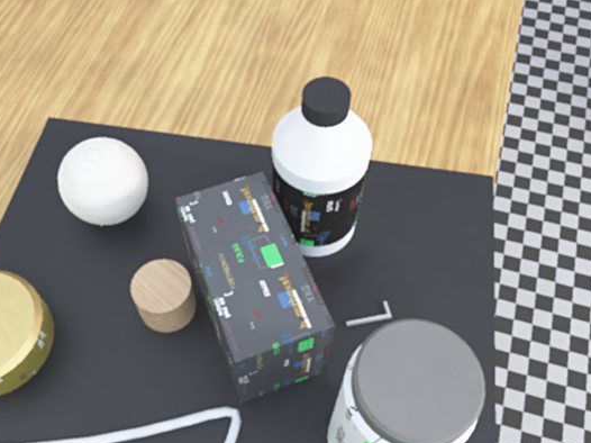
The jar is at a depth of 11.2 in.
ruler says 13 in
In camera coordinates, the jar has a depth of 13 in.
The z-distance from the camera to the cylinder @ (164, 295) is 19.4 in.
